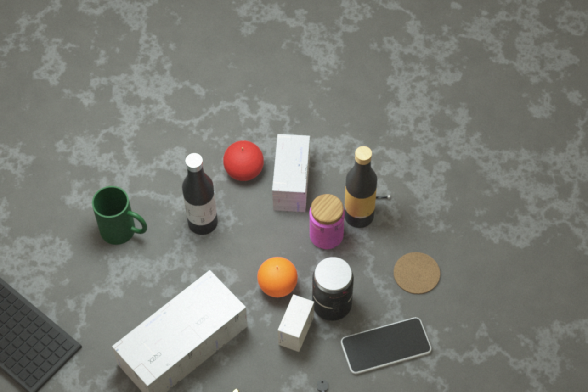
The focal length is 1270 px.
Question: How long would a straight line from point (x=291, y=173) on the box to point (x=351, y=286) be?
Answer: 0.29 meters

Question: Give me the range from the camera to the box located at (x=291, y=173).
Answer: 2.5 meters

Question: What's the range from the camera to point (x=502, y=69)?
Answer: 2.73 meters

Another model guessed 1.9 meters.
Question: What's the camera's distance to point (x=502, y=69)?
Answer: 2.73 meters

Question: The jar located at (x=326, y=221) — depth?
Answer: 2.41 meters

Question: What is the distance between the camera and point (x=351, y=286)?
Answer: 2.34 meters

